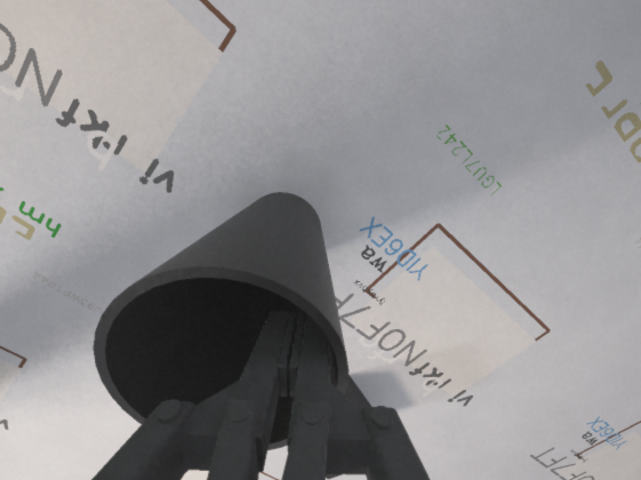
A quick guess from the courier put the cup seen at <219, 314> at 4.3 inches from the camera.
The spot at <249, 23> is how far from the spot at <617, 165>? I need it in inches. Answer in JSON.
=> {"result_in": 8.8}
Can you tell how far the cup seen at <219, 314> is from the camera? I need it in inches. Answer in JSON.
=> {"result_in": 5.3}
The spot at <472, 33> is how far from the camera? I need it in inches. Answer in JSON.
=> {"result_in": 5.5}
